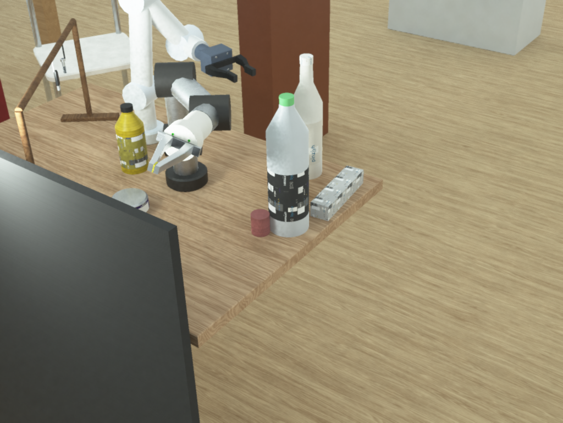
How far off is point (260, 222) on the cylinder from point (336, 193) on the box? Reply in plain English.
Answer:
Roughly 0.2 m.
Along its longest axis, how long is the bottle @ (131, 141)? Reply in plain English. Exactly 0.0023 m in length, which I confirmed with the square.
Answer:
0.0023 m can't be right. It looks like about 0.18 m.
